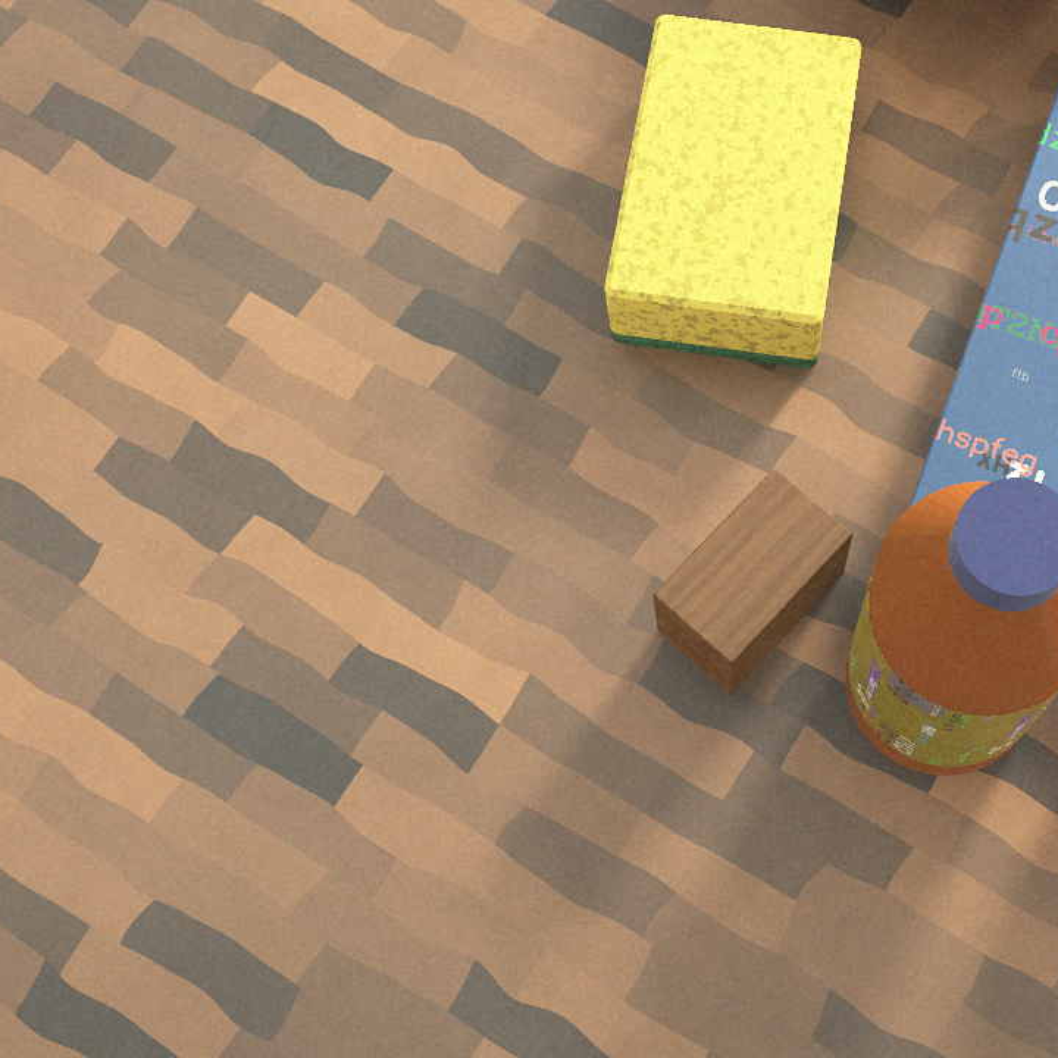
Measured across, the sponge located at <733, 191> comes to 7 cm.
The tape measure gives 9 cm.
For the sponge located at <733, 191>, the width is 9 cm.
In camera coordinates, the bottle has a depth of 51 cm.
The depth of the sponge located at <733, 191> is 68 cm.
